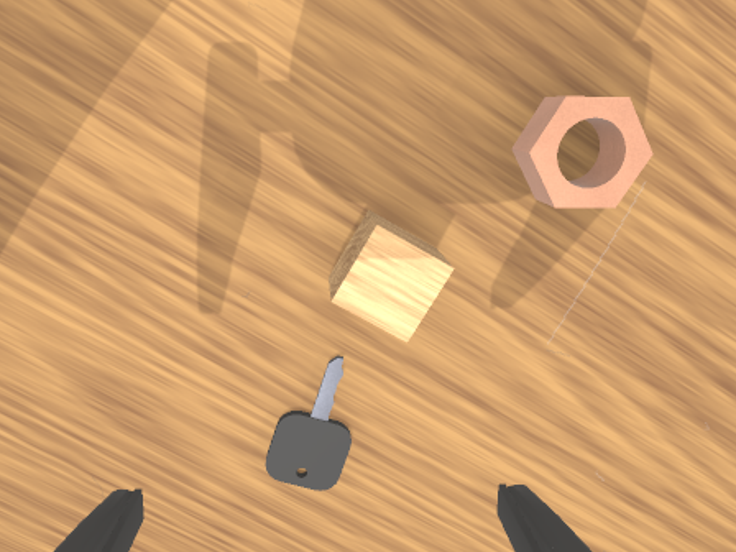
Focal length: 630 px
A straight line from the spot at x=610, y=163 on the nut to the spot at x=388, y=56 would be 75 mm long.
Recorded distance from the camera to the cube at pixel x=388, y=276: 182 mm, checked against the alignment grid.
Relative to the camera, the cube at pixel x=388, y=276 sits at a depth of 182 mm.
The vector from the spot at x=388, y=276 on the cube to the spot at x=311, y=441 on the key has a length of 73 mm.
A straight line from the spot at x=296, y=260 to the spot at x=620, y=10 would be 125 mm long.
